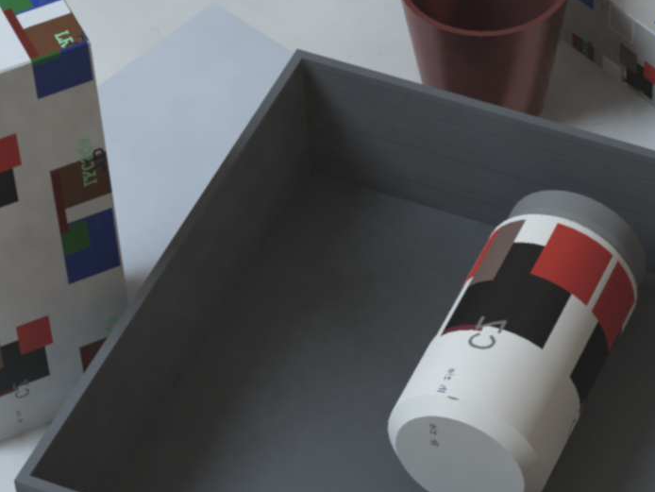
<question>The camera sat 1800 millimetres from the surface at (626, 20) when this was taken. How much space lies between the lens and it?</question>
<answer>According to the information above, 1800 millimetres.</answer>
